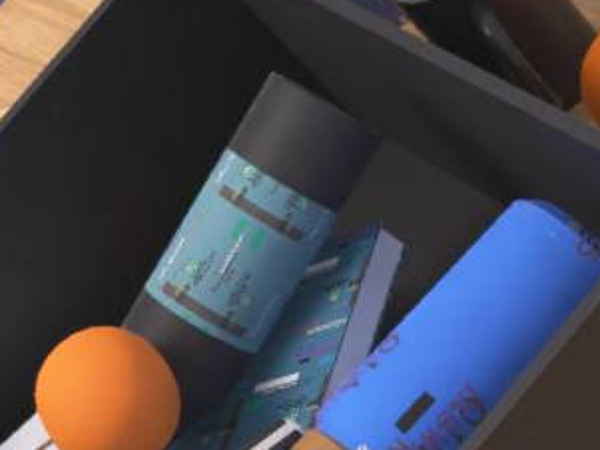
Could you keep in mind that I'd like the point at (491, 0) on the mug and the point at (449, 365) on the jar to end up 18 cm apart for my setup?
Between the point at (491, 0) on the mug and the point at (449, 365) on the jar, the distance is 25 cm.
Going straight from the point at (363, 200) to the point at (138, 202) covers 11.8 cm.
